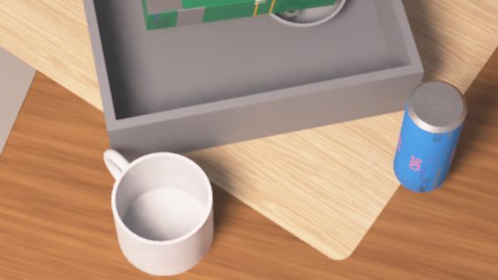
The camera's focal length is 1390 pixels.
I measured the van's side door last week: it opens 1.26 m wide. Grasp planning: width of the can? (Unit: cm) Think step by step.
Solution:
Distance from the camera ≈ 124.7 cm
Edge pixels: (402, 129), (457, 143)
Span in the image = √((457 − 402)² + (143 − 129)²) = 57 px
Real span = distance from the camera × span in the image / focal length = 124.7 × 57 / 1390 = 5.1 cm
